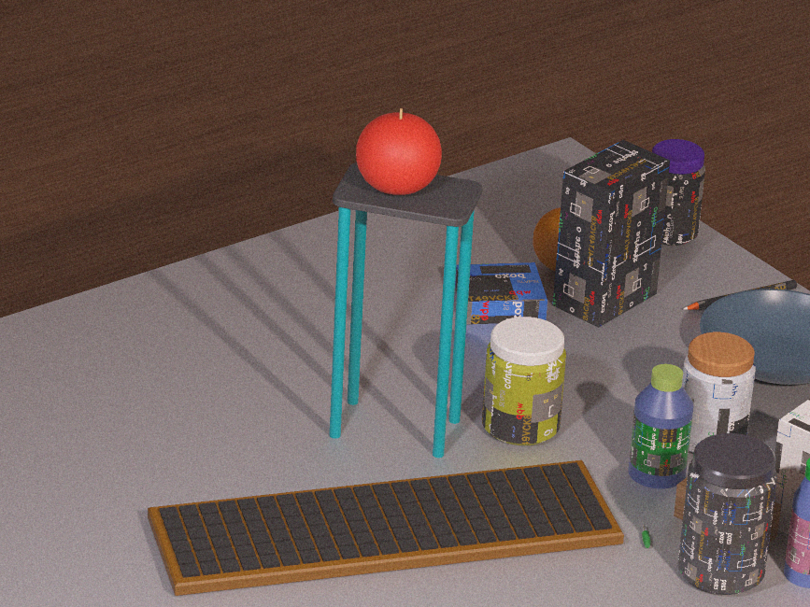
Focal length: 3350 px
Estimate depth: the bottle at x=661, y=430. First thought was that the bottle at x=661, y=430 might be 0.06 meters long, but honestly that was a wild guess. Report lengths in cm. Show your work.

Actual span ≈ 12.4 cm
Edges: (655, 487), (668, 364)
Span in the image = sqrt((668 - 655)^2 + (487 - 364)^2) = 124 px
Depth = focal length * actual span / span in the image = 3350 * 12.4 / 124 = 335.0 cm
